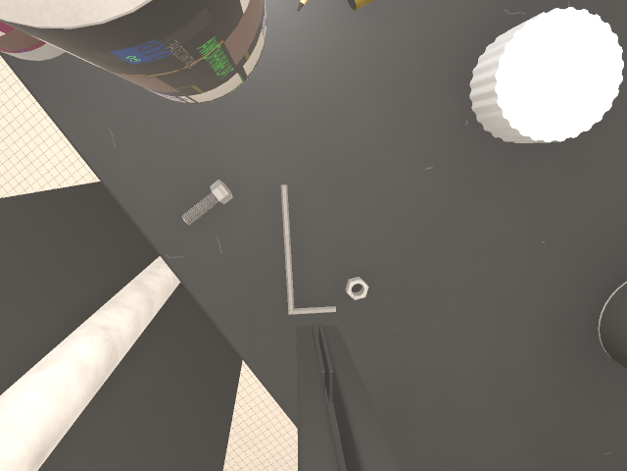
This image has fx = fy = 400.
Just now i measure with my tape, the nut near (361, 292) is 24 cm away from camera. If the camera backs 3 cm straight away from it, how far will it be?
27 cm
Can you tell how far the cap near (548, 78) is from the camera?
20.1 cm
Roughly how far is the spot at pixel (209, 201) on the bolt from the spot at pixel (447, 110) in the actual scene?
14 cm
